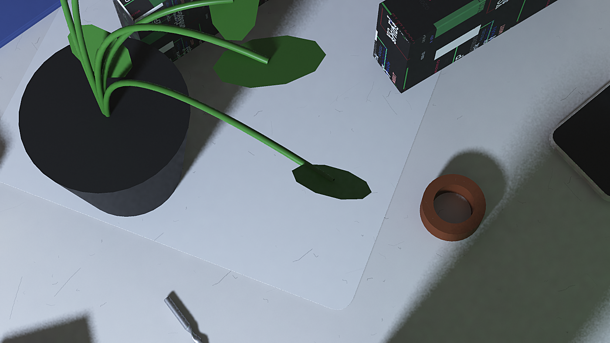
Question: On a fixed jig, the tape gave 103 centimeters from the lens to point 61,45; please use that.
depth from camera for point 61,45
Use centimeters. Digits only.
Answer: 103

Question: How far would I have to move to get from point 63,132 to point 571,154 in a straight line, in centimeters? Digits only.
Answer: 46

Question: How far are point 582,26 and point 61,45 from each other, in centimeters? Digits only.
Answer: 51

